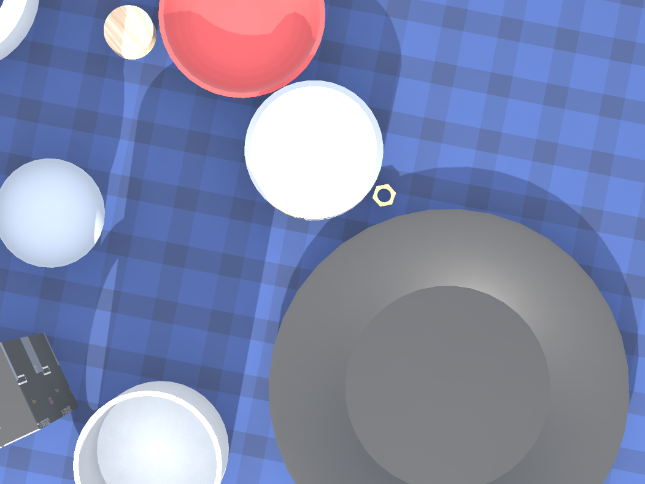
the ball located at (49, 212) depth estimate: 1.22 m
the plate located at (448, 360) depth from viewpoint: 1.28 m
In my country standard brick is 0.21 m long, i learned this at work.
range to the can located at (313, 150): 1.25 m
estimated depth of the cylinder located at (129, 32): 1.26 m
